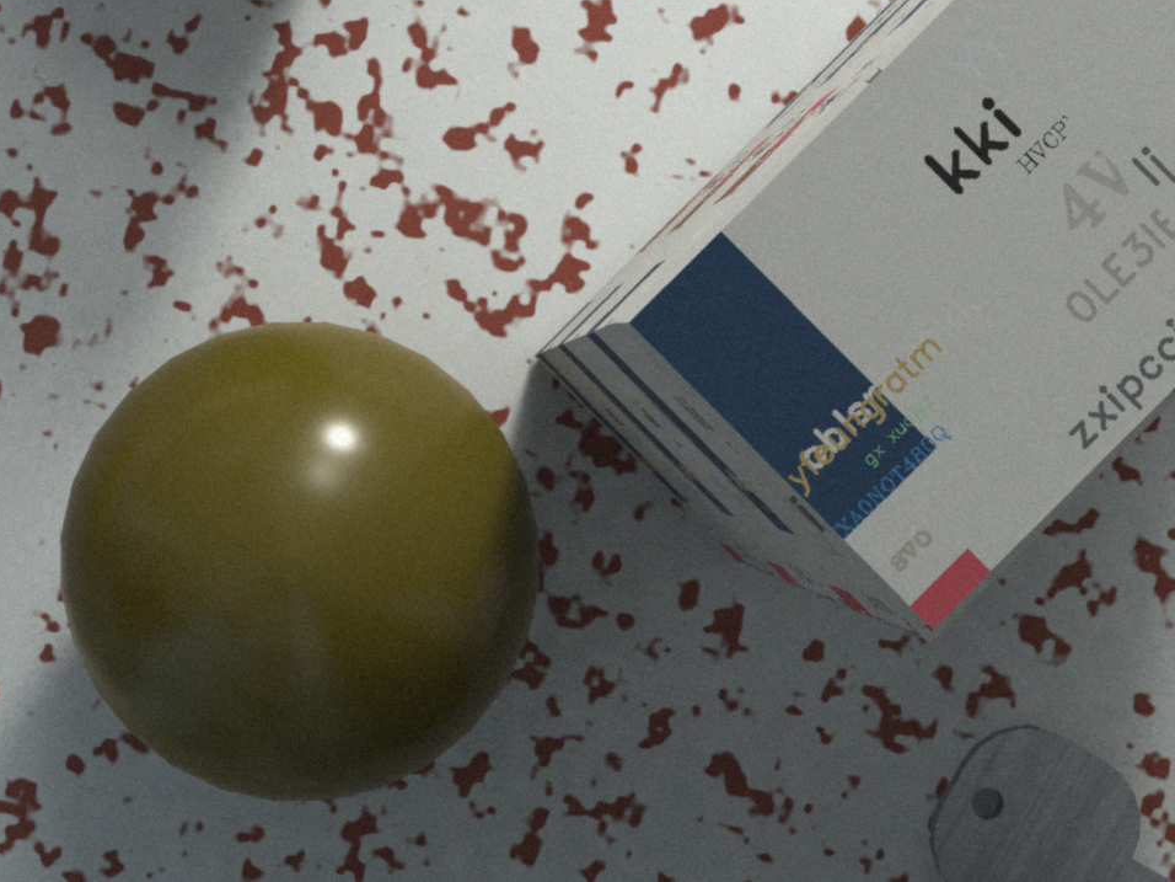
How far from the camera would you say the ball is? 39.1 centimetres
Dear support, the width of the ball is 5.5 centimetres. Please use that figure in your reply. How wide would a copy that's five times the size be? 27.5 centimetres
